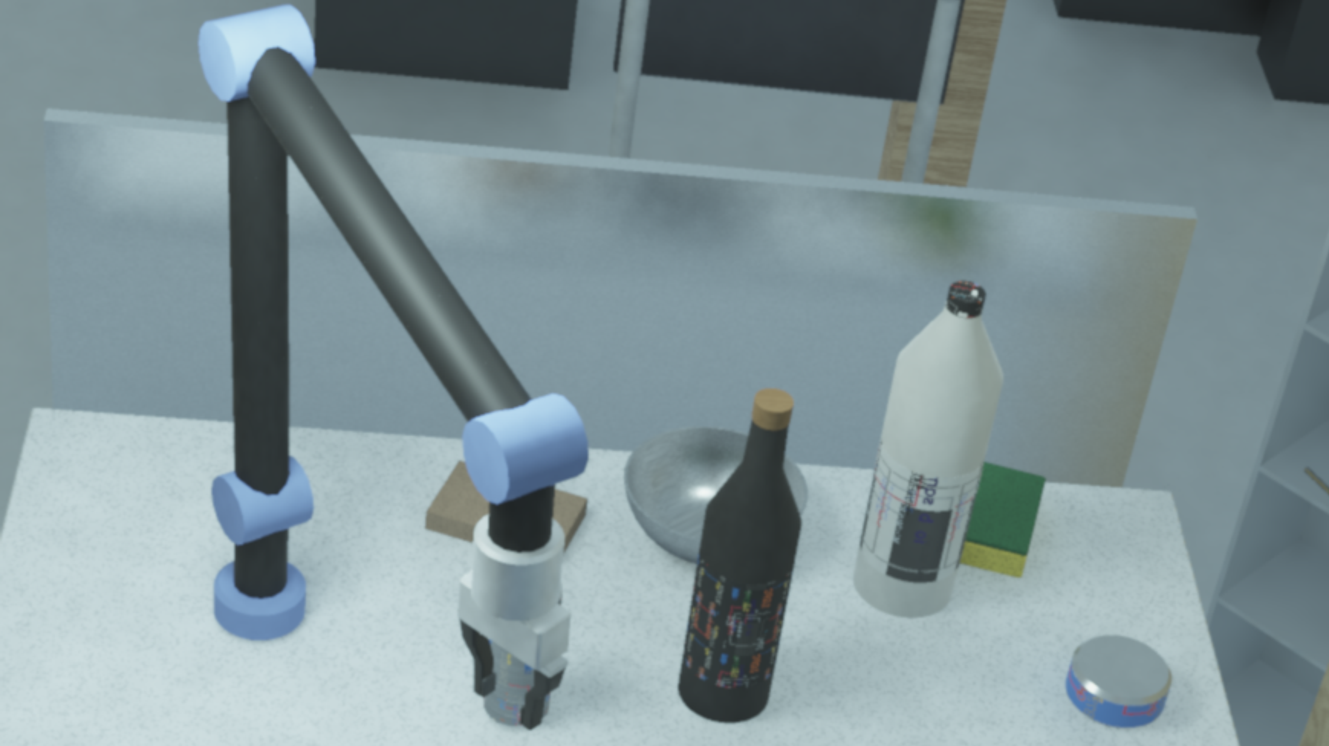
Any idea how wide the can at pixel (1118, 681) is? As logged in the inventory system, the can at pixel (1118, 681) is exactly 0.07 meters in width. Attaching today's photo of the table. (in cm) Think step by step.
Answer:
Real size = 7.0 cm, as given
There's nothing to calculate: the width is 7.0 cm.
